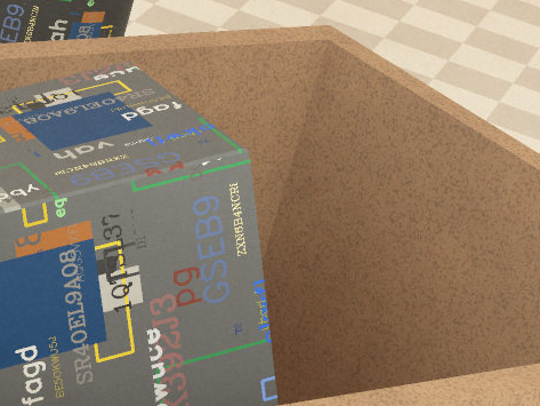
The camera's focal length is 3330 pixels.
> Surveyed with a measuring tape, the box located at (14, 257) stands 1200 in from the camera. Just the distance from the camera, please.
That 1200 in doesn't fit this picture. I'd estimate 30.5 in.
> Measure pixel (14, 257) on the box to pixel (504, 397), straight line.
4.7 in
